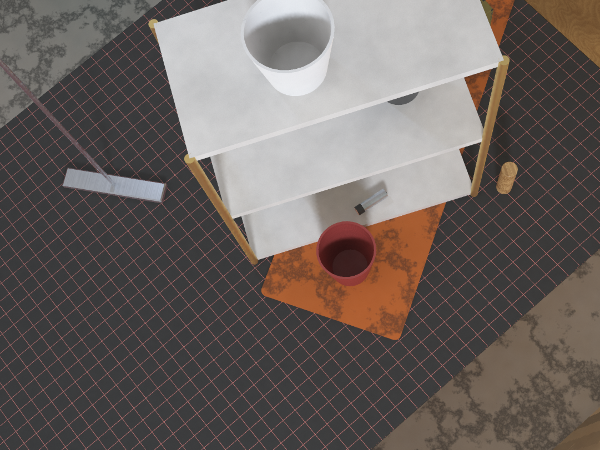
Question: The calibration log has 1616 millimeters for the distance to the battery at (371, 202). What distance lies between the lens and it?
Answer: 1616 millimeters

